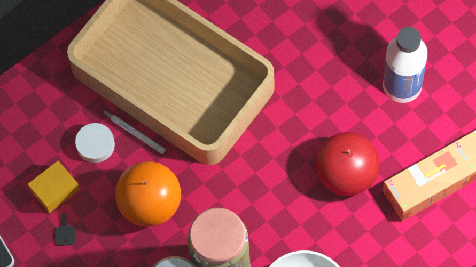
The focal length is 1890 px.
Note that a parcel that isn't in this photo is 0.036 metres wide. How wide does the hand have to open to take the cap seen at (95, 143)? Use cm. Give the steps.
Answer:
Depth ≈ 244.5 cm
Edge pixels: (77, 149), (113, 137)
Apparent size = √((113 - 77)² + (149 - 137)²) = 38 px
Actual size = depth · apparent size / focal length = 244.5 · 38 / 1890 = 4.9 cm
